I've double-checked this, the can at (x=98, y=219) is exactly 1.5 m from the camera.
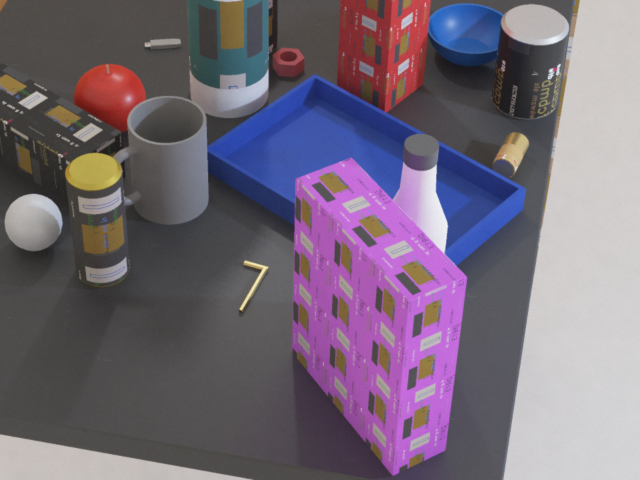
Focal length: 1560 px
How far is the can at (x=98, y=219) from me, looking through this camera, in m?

1.5 m

